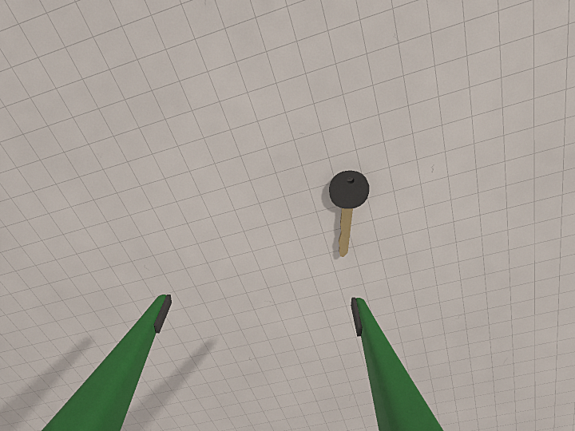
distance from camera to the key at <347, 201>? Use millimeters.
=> 208 mm
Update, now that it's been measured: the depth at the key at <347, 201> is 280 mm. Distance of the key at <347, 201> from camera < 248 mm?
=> nope
